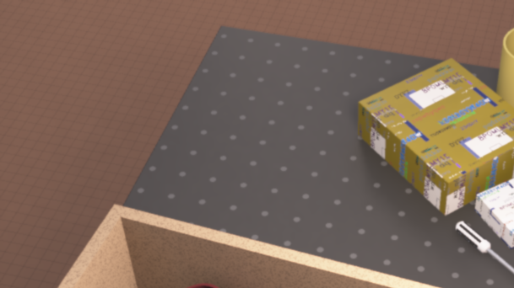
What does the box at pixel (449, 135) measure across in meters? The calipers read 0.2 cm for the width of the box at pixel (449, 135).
About 0.2 m, going by the photo. Is 0.2 cm a typo?
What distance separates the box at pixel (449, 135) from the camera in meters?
It's 1.37 m away.
